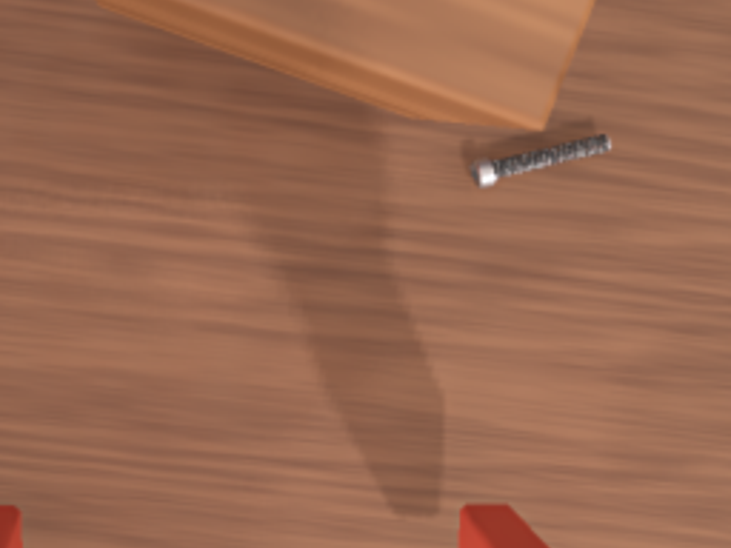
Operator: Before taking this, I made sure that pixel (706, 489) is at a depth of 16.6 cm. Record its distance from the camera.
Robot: 16.6 cm
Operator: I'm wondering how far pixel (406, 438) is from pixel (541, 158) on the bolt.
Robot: 5 cm
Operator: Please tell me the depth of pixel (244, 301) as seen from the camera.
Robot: 14.2 cm
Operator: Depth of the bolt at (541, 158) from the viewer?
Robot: 14.4 cm
